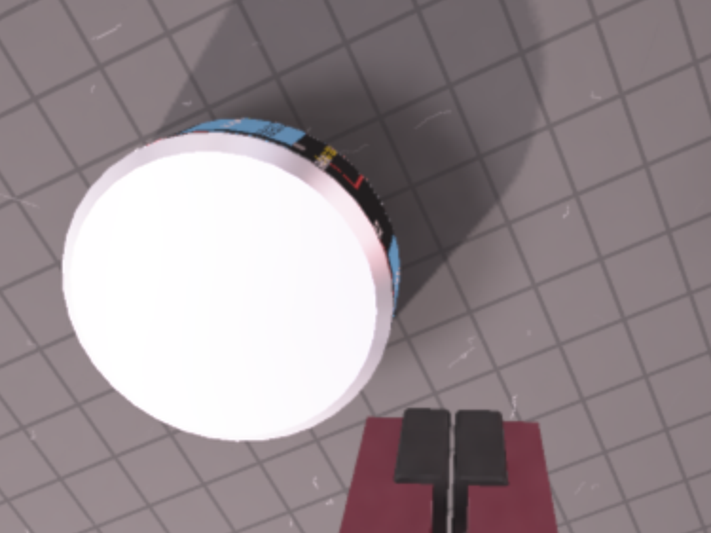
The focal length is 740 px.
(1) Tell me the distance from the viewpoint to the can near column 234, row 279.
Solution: 7.6 in
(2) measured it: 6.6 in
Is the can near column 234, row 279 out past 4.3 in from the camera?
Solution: Yep
